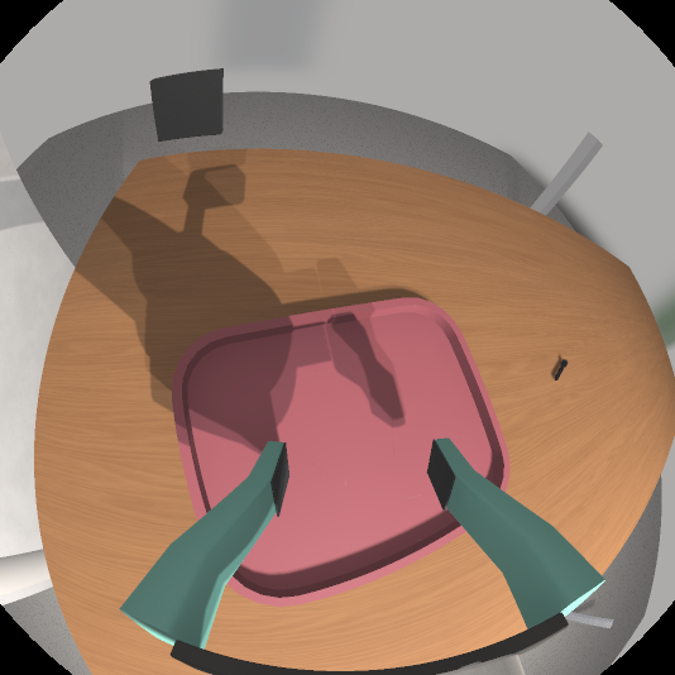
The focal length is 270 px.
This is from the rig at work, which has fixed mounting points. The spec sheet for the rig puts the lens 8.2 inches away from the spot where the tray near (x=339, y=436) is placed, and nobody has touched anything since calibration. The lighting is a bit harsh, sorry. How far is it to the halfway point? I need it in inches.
4.1 inches.
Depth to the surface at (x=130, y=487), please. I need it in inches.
6 inches.
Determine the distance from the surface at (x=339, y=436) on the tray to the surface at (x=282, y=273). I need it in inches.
6.7 inches.
